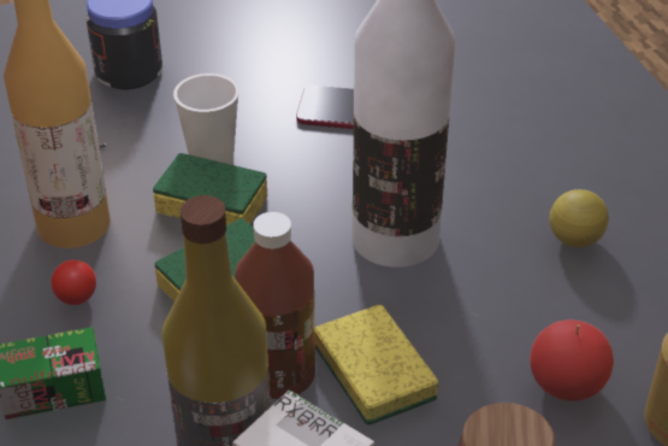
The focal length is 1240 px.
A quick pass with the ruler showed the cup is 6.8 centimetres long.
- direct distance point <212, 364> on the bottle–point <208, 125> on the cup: 35.6 centimetres
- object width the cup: 4.7 centimetres
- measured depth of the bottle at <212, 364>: 67.7 centimetres
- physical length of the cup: 6.8 centimetres
